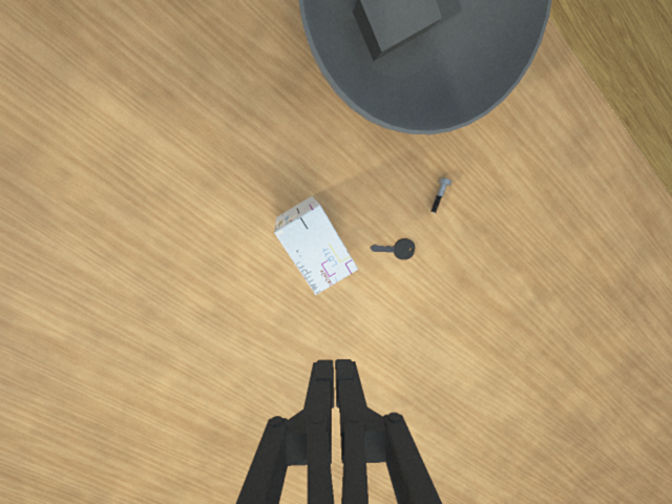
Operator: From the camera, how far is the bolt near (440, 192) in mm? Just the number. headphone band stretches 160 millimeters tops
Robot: 342
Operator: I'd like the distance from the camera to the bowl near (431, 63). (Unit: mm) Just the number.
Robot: 311
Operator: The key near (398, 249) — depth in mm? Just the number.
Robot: 360
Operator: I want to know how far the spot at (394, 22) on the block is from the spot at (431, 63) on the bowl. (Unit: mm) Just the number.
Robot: 60
